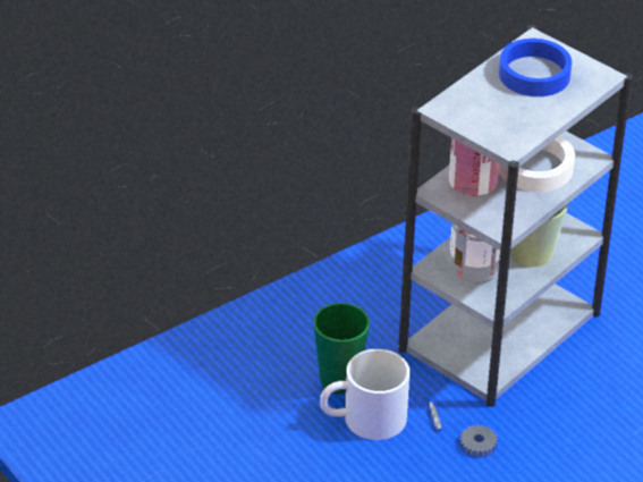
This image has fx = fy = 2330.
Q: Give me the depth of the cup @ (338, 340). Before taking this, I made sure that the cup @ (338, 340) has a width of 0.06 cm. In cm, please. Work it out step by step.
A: 0.06 cm can't be right, so I'll go by the picture.
Actual size ≈ 6.4 cm
Edges: (317, 347), (365, 341)
Apparent size = √((365 − 317)² + (347 − 341)²) = 48 px
Distance = focal length × actual size / apparent size = 2330 × 6.4 / 48 = 310.7 cm
